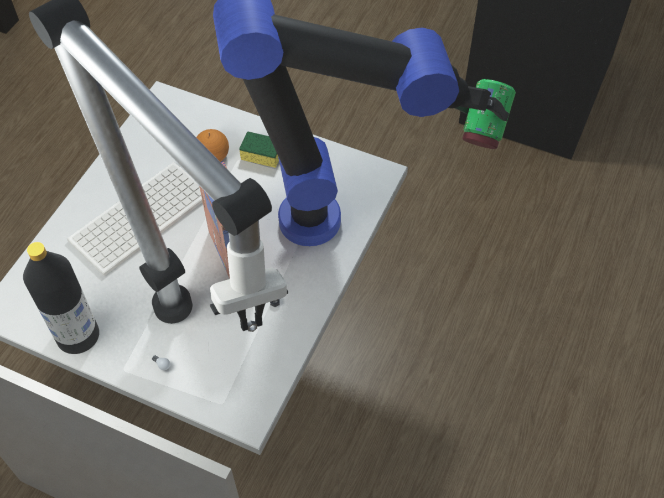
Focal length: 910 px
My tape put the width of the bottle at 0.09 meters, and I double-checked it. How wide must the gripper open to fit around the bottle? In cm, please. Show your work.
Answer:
Actual size = 9.0 cm (from the question)
Answer: 9.0 cm
